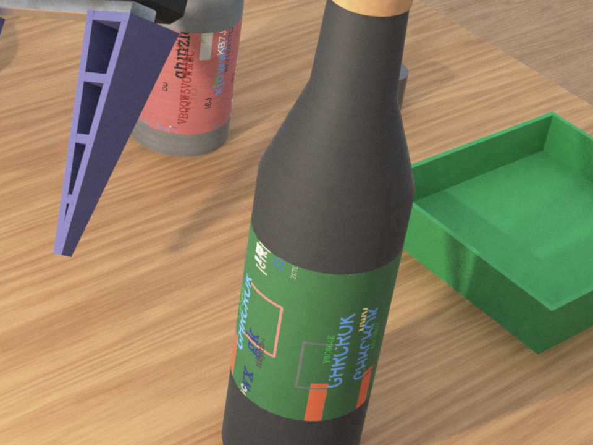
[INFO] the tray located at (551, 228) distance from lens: 0.747 metres
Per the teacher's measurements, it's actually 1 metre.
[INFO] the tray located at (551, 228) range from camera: 1 metre
